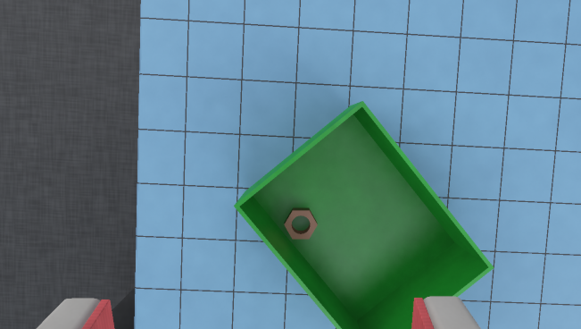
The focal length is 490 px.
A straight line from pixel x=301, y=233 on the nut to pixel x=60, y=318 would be 339 mm long.
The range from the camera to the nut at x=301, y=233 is 436 mm.
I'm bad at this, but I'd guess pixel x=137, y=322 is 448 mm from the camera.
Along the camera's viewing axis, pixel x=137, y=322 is 460 mm out.
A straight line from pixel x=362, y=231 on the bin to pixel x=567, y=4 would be 275 mm long.
